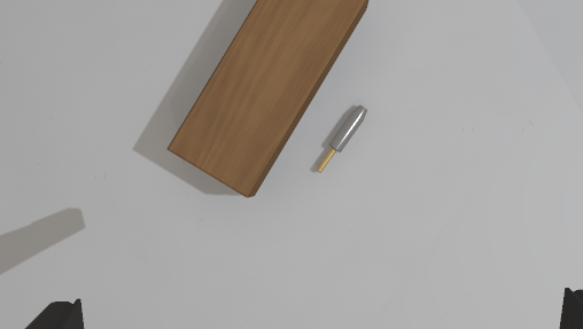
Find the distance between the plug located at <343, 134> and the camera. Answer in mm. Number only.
367
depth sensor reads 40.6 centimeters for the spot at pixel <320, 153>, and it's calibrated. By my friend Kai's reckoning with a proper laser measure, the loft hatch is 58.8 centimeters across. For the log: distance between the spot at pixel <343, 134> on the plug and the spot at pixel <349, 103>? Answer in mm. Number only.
25
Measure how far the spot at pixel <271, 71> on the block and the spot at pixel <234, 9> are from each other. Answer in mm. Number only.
75
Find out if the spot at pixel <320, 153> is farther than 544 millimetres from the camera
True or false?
false
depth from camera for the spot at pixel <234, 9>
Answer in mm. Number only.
412
